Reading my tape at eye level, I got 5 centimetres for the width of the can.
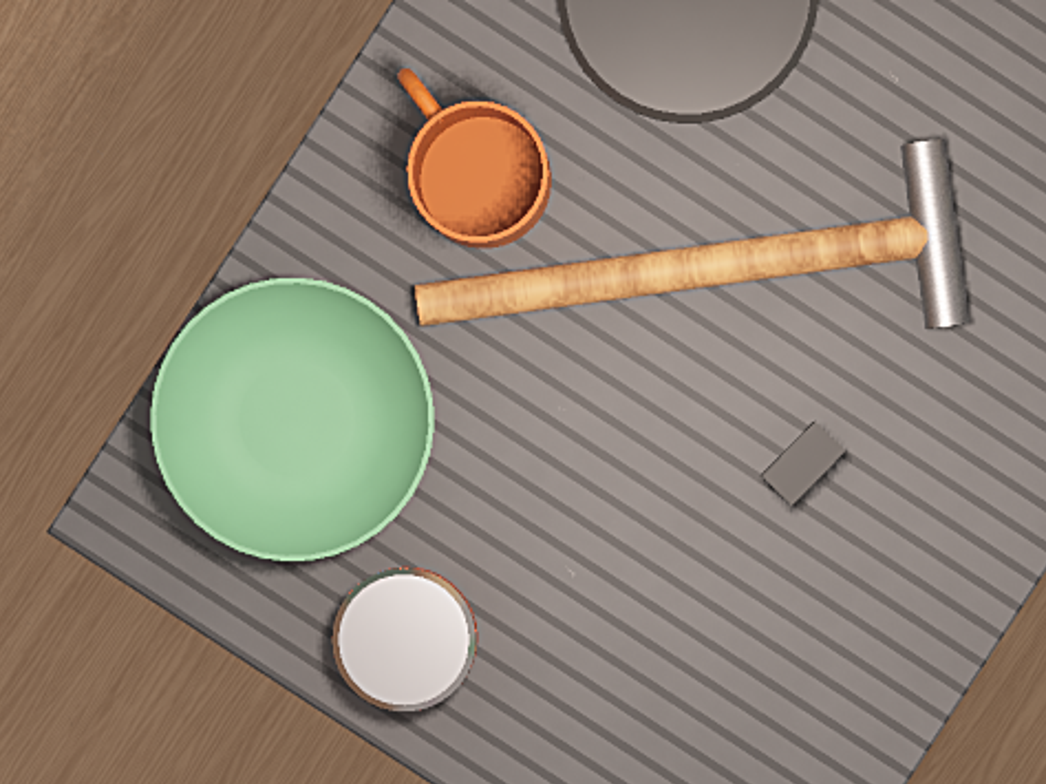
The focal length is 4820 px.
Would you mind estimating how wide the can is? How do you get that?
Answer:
Actual size = 5.0 cm (from the question)
There's nothing to calculate: the width is 5.0 cm.
